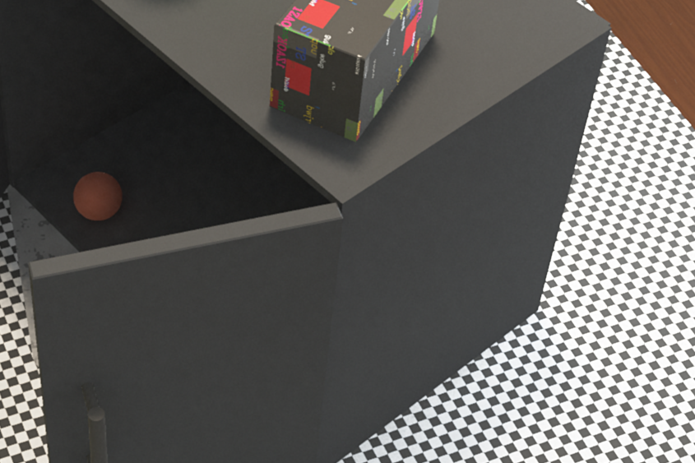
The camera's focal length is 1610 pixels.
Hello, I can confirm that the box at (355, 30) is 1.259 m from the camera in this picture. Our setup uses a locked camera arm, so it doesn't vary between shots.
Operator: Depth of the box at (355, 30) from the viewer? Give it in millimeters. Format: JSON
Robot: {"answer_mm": 1259}
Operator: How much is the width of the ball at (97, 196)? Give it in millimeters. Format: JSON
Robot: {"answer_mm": 51}
